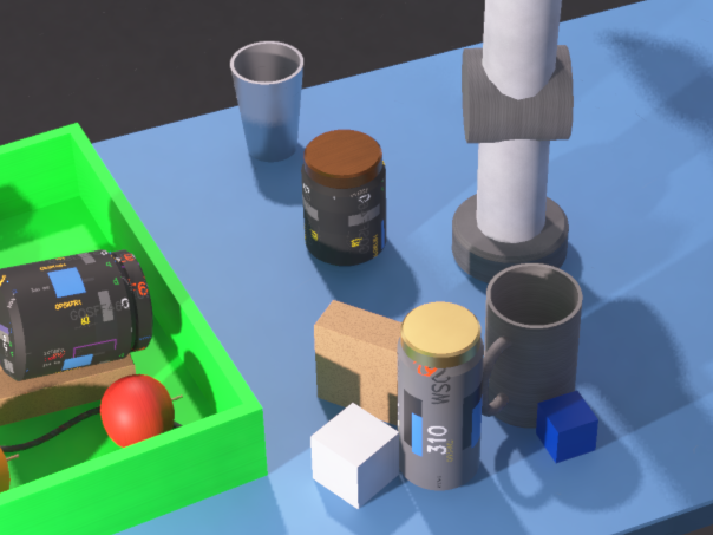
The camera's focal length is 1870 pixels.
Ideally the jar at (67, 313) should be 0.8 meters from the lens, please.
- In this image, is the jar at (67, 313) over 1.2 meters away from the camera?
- yes
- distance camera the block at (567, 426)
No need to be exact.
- approx. 1.4 meters
